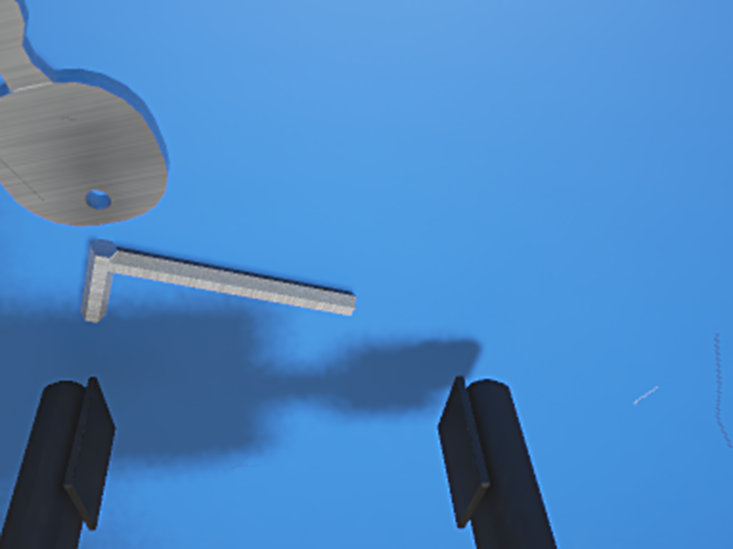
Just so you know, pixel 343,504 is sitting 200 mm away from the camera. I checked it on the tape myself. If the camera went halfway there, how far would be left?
100 mm
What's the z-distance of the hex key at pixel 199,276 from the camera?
Approx. 105 mm
